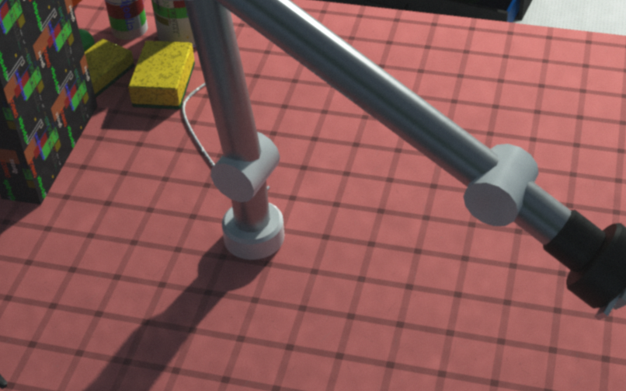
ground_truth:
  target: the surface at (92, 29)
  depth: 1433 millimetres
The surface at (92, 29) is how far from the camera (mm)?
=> 1433 millimetres
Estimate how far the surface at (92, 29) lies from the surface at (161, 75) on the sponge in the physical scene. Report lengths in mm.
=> 188 millimetres
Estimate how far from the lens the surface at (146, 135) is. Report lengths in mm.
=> 1275 millimetres
